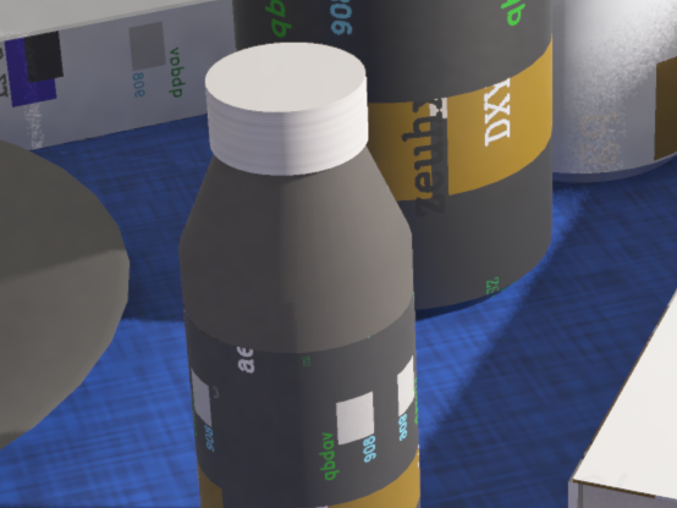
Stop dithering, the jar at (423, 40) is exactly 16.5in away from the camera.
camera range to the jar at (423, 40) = 16.5in
